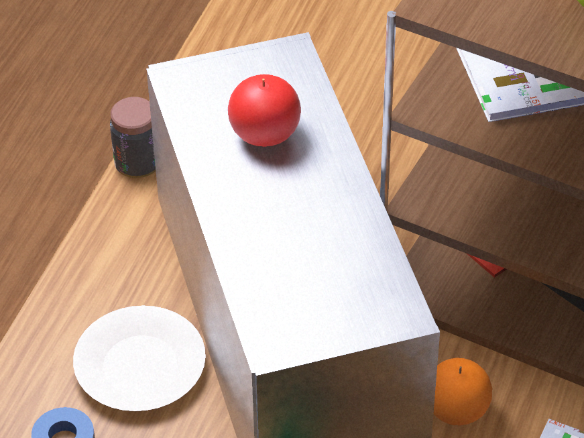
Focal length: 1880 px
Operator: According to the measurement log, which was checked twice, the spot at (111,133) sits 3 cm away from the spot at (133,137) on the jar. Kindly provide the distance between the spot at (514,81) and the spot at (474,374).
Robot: 29 cm
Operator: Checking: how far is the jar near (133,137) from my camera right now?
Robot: That's 203 cm.
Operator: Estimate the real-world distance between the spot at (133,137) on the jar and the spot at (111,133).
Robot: From what you told me, 3 cm.
